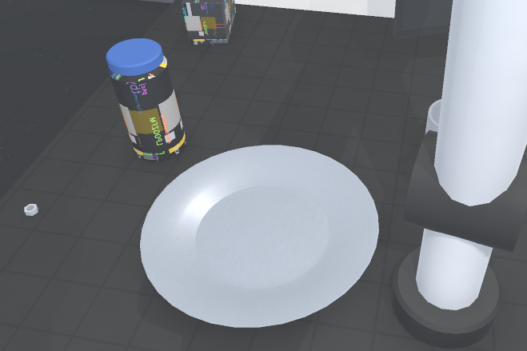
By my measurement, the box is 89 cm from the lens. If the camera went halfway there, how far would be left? 44.5 cm
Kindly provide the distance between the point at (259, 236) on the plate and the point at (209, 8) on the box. around 44.2 cm
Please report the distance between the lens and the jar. around 64.8 cm
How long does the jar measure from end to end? around 15.5 cm
